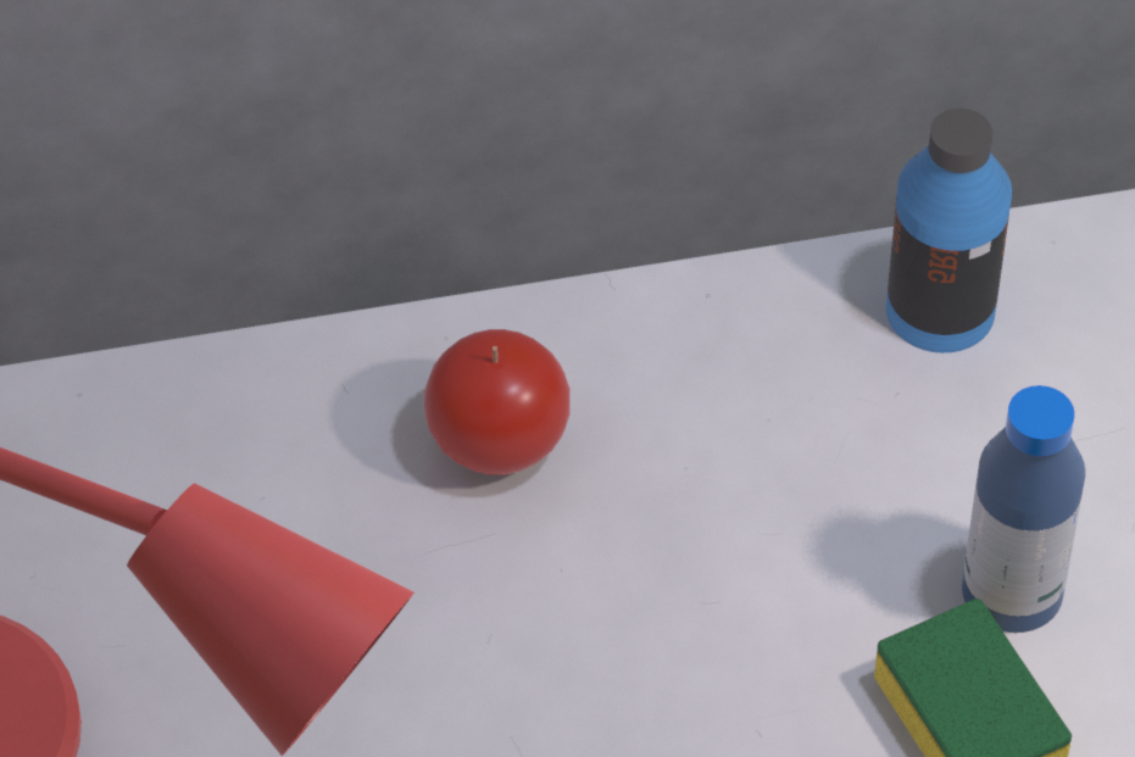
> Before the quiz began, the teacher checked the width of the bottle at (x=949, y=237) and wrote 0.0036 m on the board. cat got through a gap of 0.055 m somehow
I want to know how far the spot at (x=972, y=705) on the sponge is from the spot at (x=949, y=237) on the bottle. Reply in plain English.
Somewhere around 0.23 m.
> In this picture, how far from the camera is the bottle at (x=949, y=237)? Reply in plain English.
1.69 m, roughly.
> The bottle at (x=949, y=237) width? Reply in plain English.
Roughly 0.05 m. The 0.0036 m figure must have the wrong number or unit.
